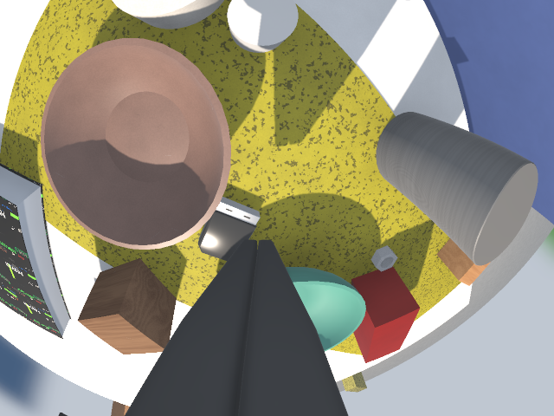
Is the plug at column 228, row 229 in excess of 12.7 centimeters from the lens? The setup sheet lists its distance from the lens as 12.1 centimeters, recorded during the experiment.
Nope
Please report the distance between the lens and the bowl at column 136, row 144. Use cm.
9.5
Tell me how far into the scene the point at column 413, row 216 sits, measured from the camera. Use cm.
14.9
